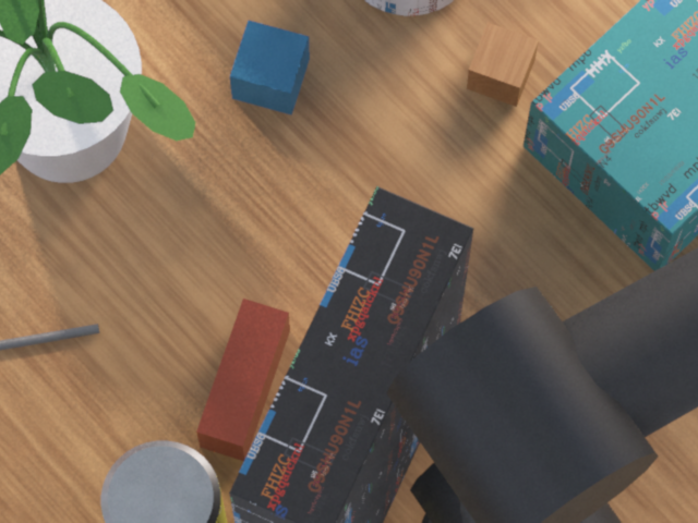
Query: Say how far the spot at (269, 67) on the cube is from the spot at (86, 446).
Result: around 0.25 m
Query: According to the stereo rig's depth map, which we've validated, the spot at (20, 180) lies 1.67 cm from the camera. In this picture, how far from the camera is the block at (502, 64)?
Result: around 1.66 m
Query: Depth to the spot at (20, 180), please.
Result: That 1.67 cm doesn't fit this picture. I'd estimate 1.67 m.
